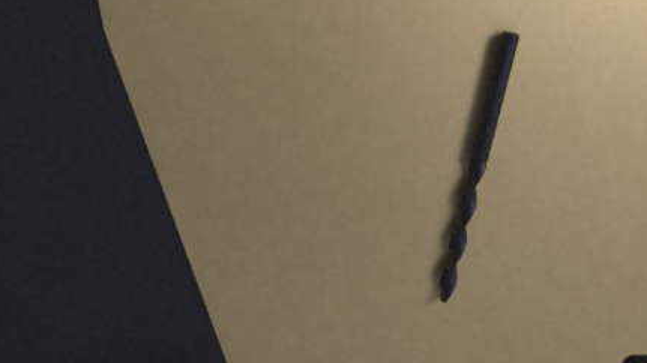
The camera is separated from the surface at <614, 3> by 15.2 centimetres.
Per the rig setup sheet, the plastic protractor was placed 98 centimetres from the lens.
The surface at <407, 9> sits 14.8 centimetres from the camera.
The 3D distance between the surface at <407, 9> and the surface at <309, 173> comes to 3.6 centimetres.
